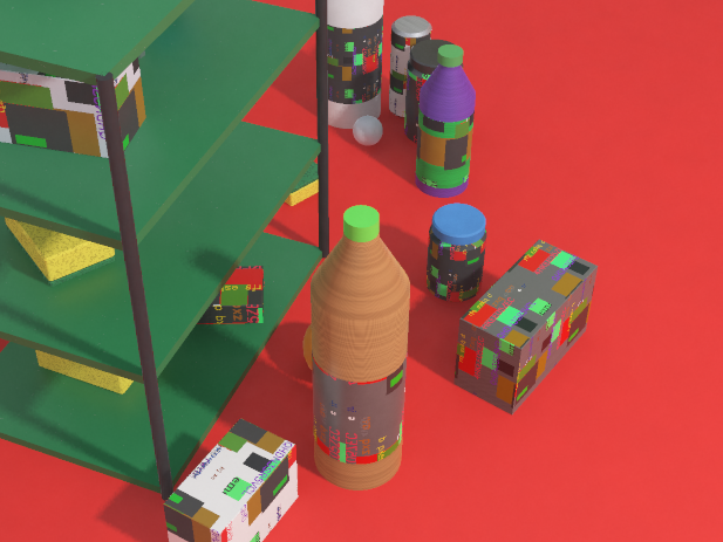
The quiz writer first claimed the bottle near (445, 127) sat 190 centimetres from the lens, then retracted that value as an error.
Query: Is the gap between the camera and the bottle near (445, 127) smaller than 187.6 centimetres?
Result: Yes
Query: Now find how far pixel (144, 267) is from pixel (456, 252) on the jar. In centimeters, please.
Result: 35.2 centimetres
